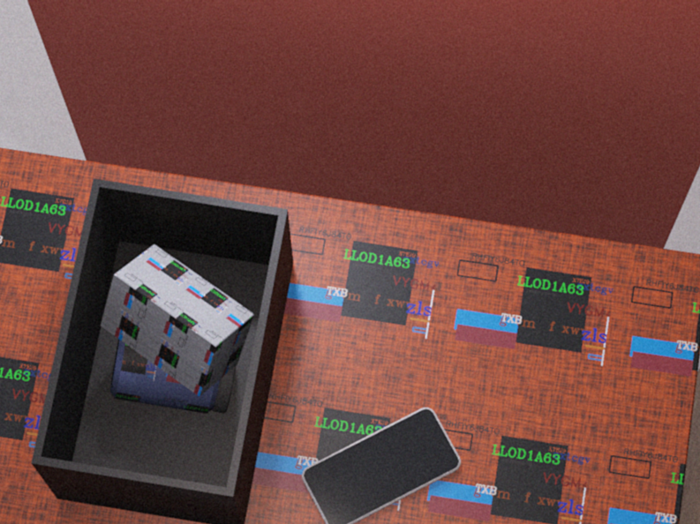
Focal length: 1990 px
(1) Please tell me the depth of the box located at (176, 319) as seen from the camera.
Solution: 1.97 metres.
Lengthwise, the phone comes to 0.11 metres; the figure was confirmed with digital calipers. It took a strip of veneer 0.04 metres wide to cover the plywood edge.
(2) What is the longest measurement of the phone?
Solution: 0.11 metres.
